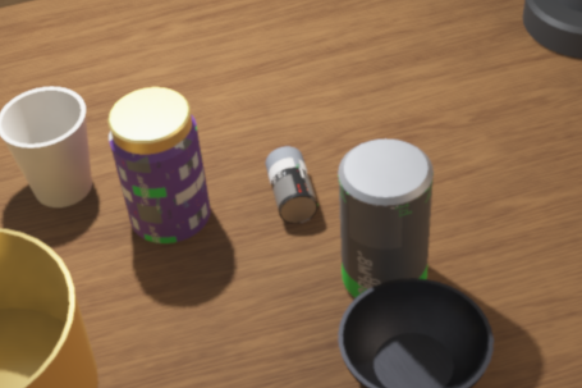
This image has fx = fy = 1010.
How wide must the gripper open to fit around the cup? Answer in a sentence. That'd be about 6.5 centimeters.
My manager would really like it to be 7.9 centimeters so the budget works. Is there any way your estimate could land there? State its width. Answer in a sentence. I'd estimate 6.5 centimeters.
